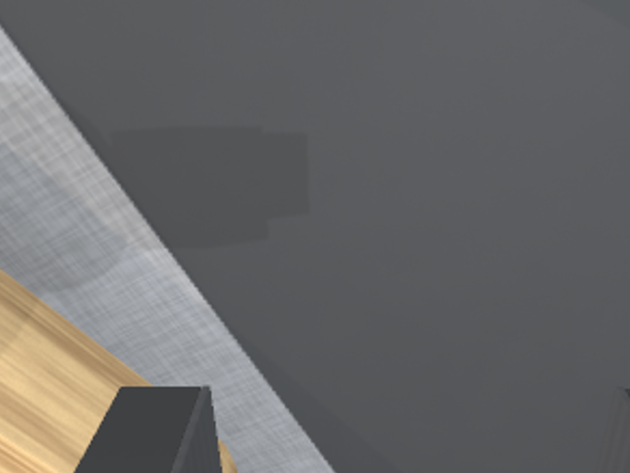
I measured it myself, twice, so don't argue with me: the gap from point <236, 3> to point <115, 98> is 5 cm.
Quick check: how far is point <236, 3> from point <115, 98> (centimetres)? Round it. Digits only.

5

